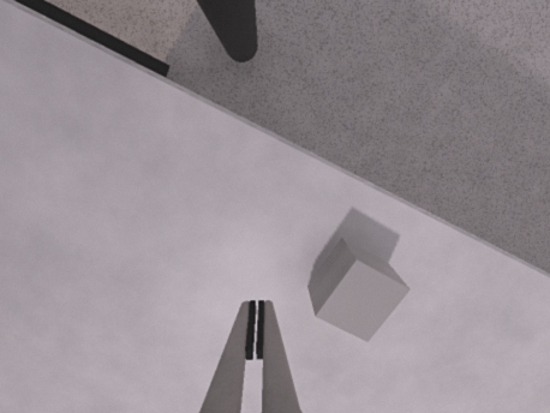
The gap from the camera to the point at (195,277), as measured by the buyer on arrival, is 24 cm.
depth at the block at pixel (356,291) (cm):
21
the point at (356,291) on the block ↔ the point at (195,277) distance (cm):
12
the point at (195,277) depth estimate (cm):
24
